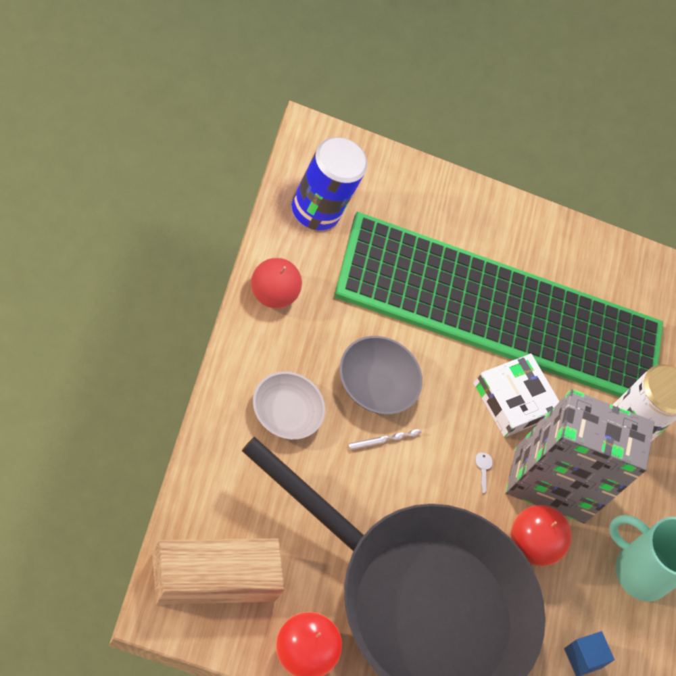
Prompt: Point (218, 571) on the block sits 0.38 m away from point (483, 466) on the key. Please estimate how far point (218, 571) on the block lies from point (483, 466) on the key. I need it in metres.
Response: 0.38

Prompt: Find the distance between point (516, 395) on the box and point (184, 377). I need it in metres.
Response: 0.81

